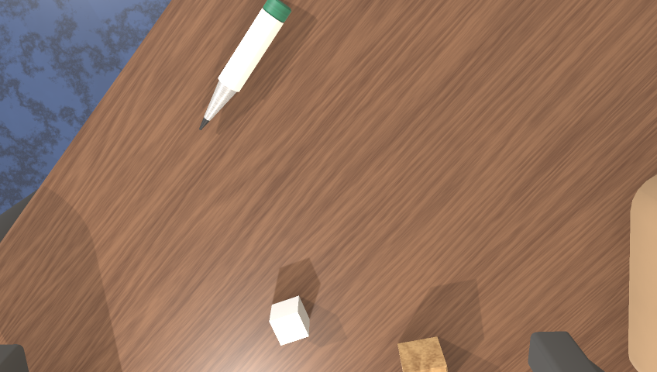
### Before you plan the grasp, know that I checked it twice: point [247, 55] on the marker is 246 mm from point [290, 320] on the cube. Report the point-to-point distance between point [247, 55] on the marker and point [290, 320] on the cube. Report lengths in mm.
It comes to 246 mm.

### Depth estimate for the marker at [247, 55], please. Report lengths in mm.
The camera is 436 mm from the marker at [247, 55].

